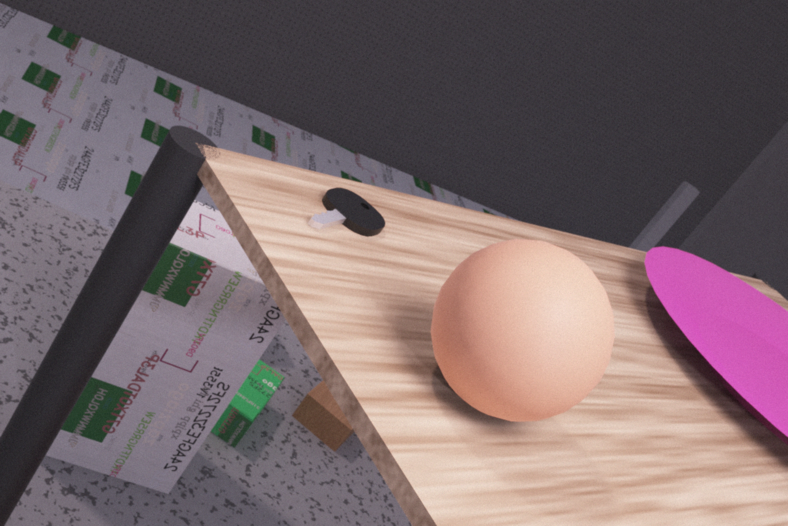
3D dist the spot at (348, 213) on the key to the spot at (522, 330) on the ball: 0.111m.
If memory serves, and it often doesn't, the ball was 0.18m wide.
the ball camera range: 0.278m.
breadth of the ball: 0.055m.
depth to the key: 0.367m.
